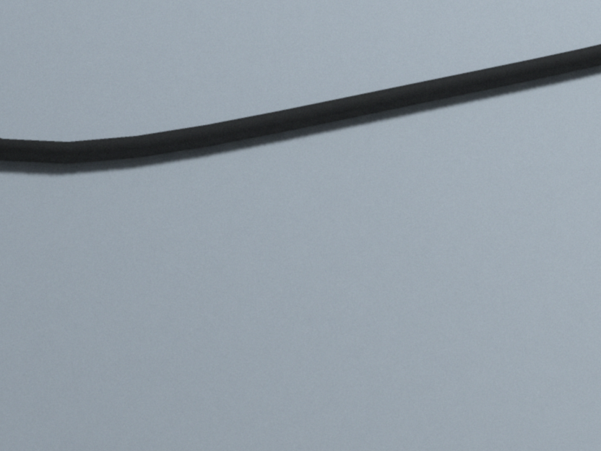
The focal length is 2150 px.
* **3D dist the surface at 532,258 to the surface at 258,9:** 0.11 m.
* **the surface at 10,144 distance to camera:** 0.47 m.
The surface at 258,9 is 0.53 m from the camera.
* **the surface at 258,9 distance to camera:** 0.53 m.
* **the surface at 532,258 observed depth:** 0.46 m.
